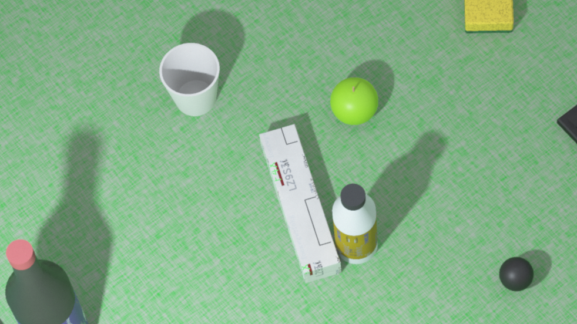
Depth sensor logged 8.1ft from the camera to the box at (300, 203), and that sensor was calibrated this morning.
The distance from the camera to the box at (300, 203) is 8.1ft.
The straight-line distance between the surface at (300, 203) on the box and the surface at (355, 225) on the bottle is 0.4ft.
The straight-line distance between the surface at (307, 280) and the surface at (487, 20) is 1.4ft.
